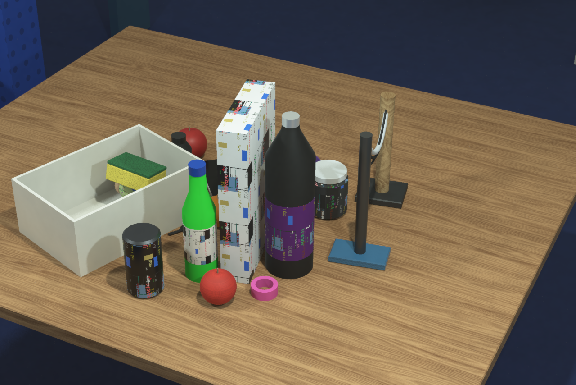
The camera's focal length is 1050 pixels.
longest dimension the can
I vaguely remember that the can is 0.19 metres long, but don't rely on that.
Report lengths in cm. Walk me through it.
Distance ≈ 183.2 cm
Opposite edges: (140, 222), (146, 298)
Apparent span = √((146 - 140)² + (298 - 222)²) = 76 px
True span = distance × apparent span / focal length = 183.2 × 76 / 1050 = 13.3 cm
